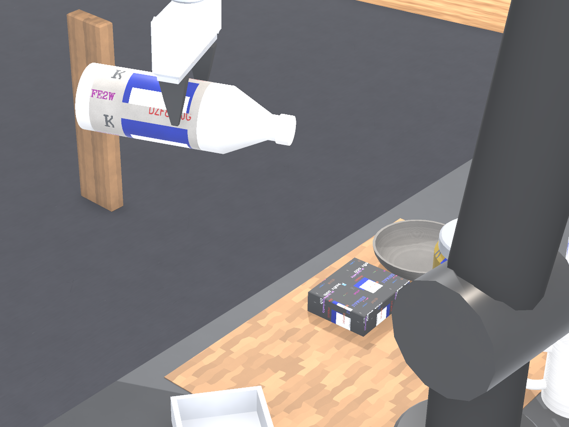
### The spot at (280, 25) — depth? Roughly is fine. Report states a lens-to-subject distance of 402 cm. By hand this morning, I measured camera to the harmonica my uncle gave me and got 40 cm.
402 cm

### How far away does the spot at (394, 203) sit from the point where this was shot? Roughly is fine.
~308 cm

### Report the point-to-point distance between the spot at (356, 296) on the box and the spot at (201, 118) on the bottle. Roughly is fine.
~27 cm

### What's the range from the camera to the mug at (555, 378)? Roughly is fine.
~121 cm

